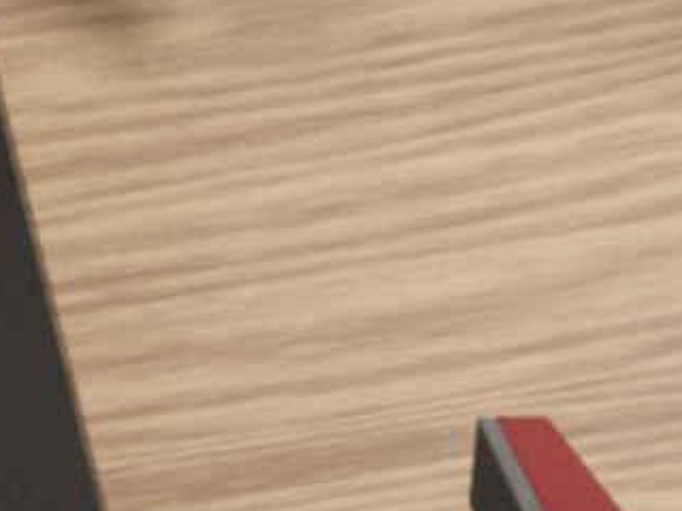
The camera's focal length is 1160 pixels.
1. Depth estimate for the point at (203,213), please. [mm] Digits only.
228
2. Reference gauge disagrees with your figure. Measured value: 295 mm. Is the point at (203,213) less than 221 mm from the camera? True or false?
False
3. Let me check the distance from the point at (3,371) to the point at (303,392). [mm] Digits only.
1026
